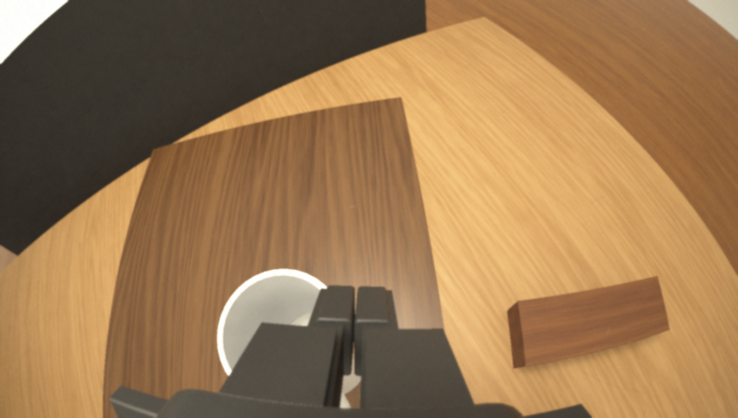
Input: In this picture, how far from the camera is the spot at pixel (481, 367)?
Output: approx. 0.2 m
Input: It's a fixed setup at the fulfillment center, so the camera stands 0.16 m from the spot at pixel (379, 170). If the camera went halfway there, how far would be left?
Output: 0.08 m
